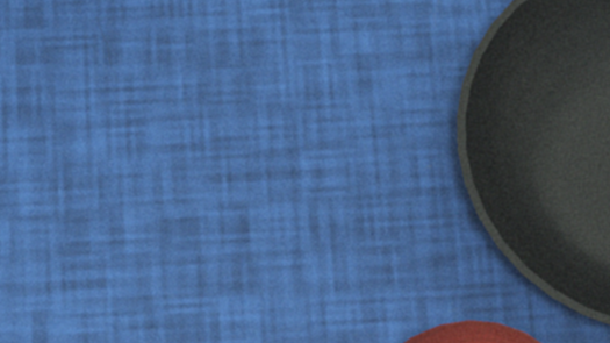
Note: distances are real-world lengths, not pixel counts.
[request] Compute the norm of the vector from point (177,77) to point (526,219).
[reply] Approx. 141 millimetres.
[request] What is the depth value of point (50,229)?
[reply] Approx. 849 millimetres.
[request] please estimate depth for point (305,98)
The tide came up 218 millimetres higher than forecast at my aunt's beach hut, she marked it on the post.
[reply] Approx. 872 millimetres.
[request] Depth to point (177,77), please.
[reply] Approx. 873 millimetres.
